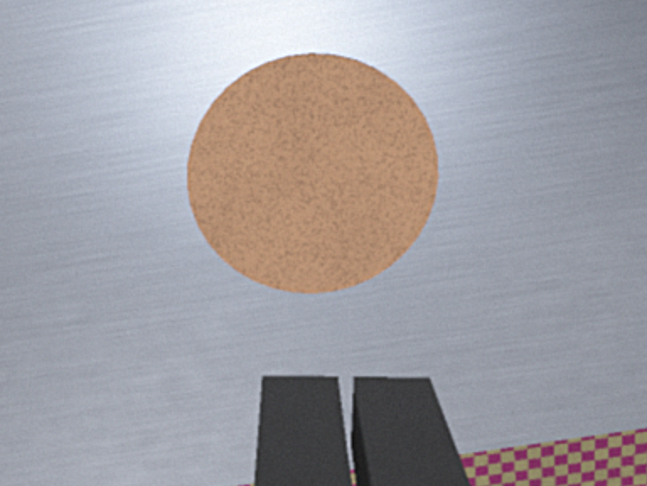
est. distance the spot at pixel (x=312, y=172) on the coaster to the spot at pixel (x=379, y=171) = 2.7 cm.
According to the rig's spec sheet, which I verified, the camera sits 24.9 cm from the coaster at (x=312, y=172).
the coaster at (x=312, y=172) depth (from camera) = 24.9 cm.
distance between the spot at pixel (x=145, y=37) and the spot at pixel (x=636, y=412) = 29.6 cm.
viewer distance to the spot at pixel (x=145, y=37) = 22.4 cm.
